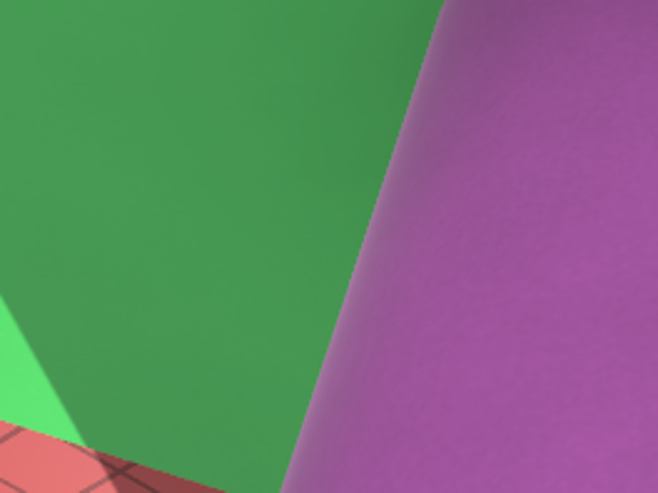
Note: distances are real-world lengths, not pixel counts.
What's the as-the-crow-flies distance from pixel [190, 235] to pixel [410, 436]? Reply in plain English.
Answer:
The straight-line distance between pixel [190, 235] and pixel [410, 436] is 92 mm.
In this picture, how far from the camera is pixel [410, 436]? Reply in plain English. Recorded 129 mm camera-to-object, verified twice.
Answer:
The depth of pixel [410, 436] is 129 mm.
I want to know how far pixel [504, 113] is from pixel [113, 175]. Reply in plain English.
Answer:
Measured point to point, pixel [504, 113] and pixel [113, 175] are 70 mm apart.
